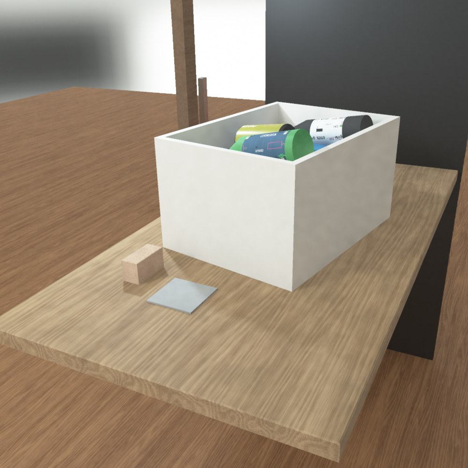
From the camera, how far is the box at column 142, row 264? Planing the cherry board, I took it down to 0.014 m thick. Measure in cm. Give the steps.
Actual size ≈ 5.2 cm
Endpoints: (134, 251), (150, 276)
Size in the image = √((150 - 134)² + (276 - 251)²) = 30 px
Focal length ≈ 550 px
Depth = focal length · actual size / size in the image = 550 · 5.2 / 30 = 95.3 cm
